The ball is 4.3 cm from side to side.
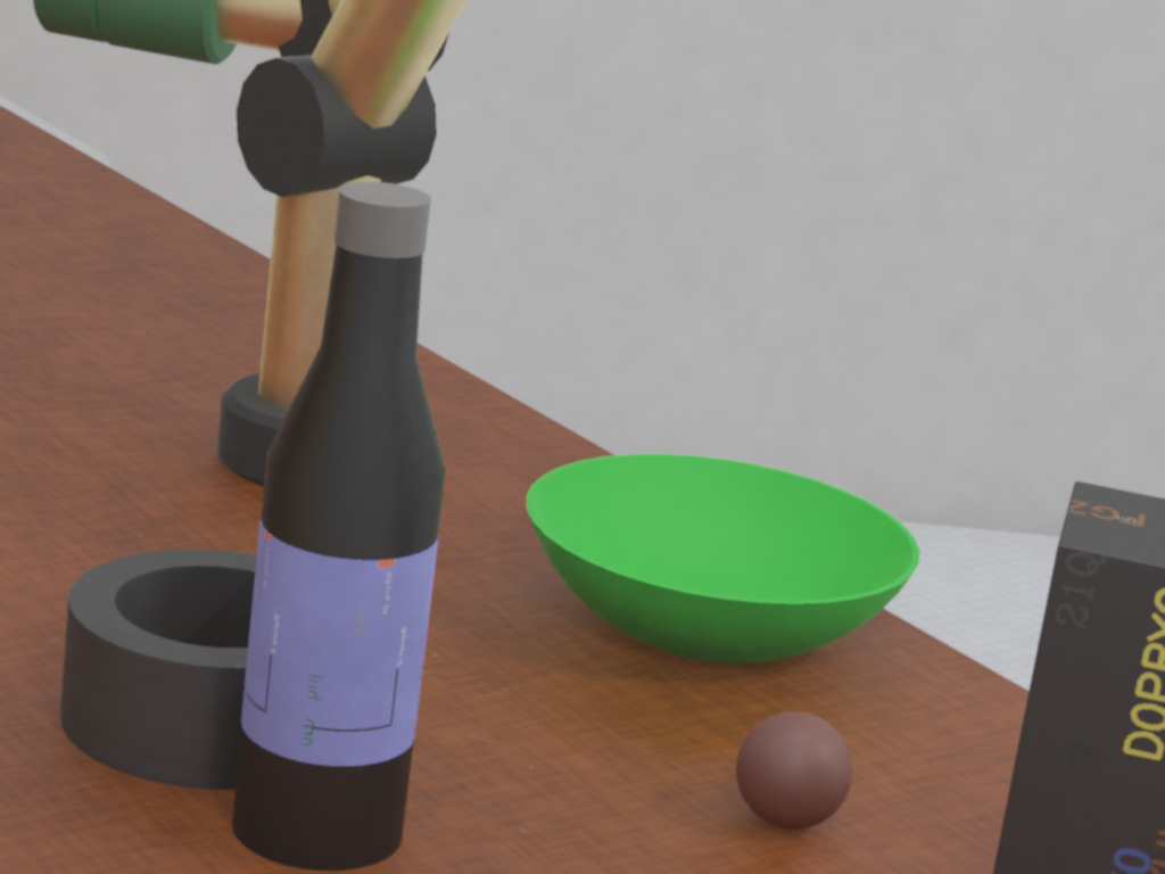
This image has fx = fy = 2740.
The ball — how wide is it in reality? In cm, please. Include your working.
True span ≈ 4.3 cm (as stated)
Answer: 4.3 cm
